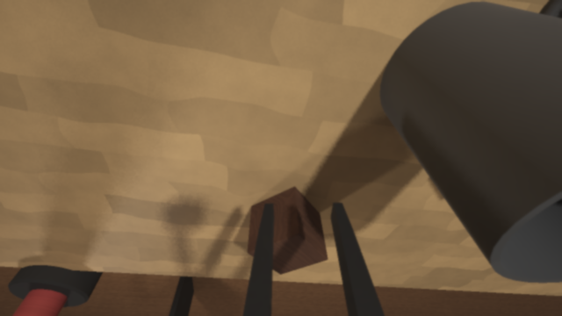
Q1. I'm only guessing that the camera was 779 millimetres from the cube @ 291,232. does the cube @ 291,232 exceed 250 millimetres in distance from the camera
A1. No.

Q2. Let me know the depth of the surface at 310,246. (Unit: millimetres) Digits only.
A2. 193

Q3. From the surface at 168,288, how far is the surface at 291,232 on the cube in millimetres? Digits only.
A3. 2379

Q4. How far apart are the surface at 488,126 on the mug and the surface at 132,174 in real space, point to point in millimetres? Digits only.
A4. 235

